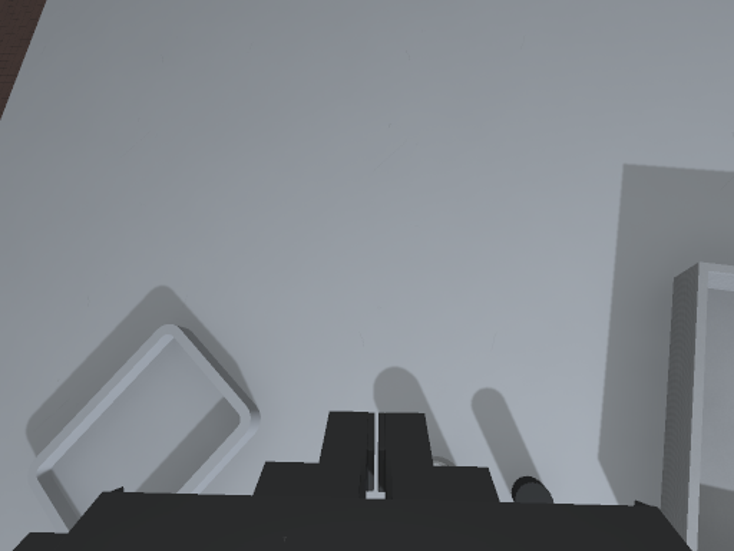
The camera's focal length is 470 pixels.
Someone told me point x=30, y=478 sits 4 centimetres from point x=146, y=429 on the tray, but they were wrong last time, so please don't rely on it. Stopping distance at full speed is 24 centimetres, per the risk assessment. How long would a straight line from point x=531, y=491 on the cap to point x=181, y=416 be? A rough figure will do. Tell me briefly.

I get 20 centimetres.

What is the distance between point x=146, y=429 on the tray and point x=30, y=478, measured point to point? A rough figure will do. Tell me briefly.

~8 centimetres

